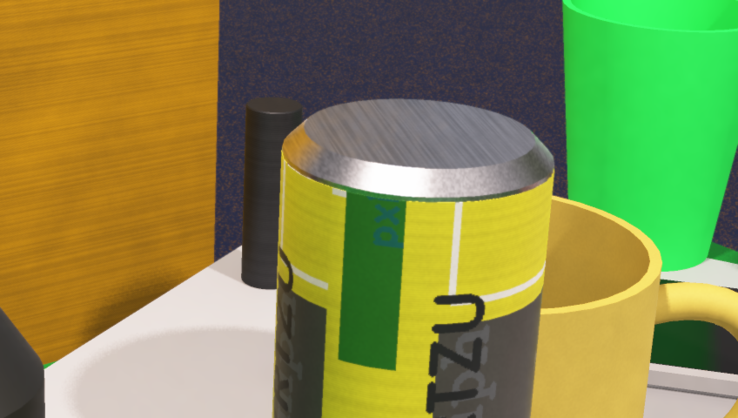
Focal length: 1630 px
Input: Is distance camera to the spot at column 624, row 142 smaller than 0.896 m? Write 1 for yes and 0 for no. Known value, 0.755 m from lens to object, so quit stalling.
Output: 1
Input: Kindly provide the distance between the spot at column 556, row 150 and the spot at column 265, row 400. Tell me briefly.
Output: Straight line: 3.94 m.
